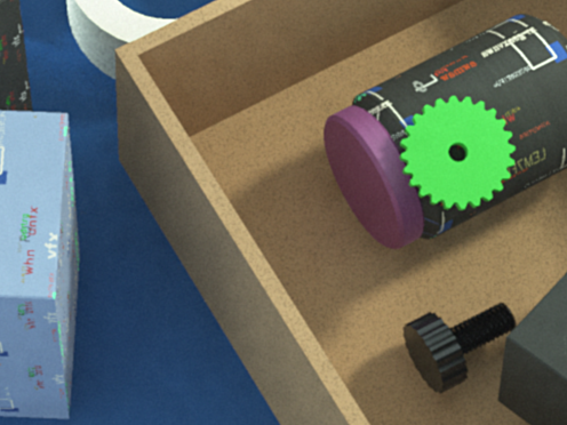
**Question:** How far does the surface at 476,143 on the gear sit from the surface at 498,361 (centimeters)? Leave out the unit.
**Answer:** 12

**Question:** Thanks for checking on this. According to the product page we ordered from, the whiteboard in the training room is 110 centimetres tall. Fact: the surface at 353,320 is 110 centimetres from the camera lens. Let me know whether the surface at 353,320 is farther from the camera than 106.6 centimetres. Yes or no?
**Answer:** Yes

